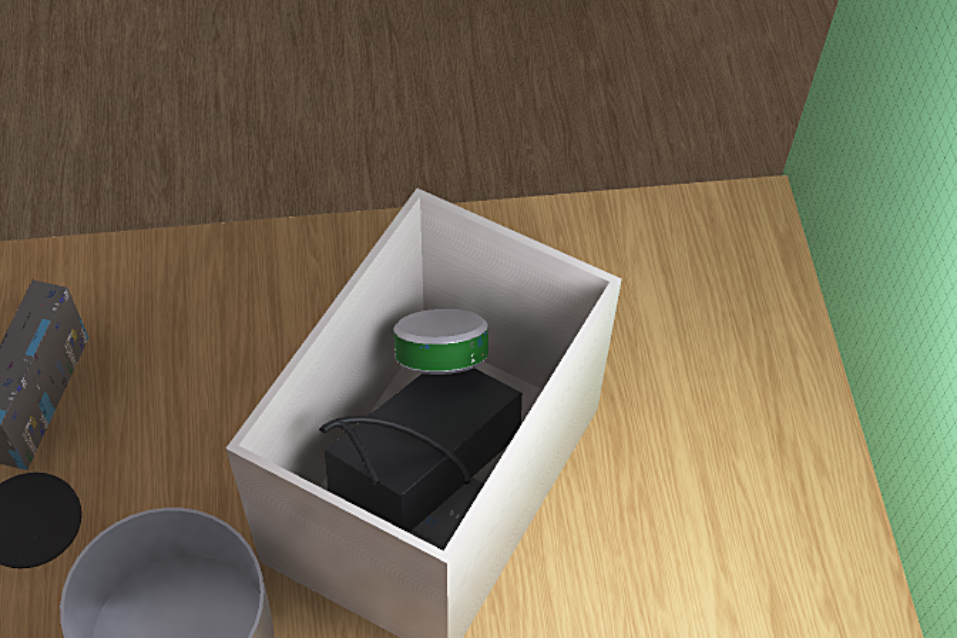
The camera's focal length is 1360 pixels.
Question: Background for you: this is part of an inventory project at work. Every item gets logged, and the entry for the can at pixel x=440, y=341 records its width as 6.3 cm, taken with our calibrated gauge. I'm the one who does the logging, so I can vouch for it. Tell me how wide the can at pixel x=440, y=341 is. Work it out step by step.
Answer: Actual span ≈ 6.3 cm, as given
Answer: 6.3 cm
